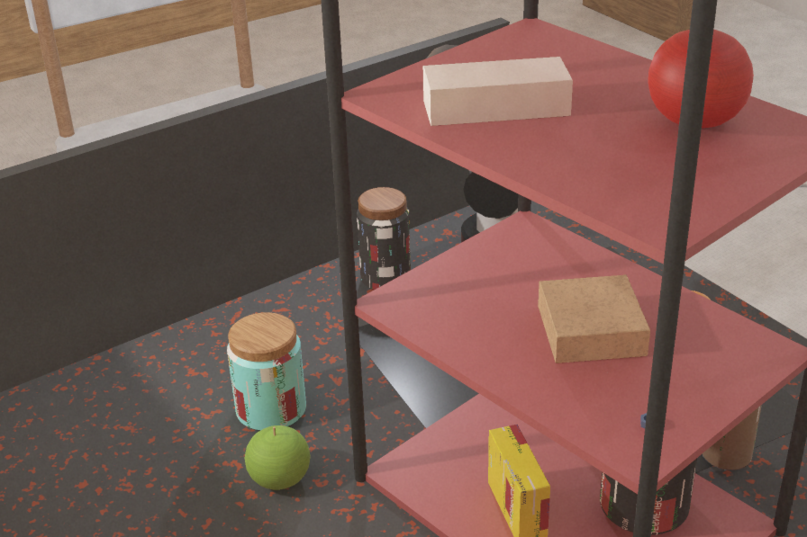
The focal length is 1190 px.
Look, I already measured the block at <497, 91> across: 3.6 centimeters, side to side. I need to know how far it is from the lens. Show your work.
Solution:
Physical size ≈ 3.6 cm (as stated)
Endpoints: (496, 61), (500, 121)
Apparent size = √((500 - 496)² + (121 - 61)²) = 60 px
Depth = focal length × physical size / apparent size = 1190 × 3.6 / 60 = 71.4 cm
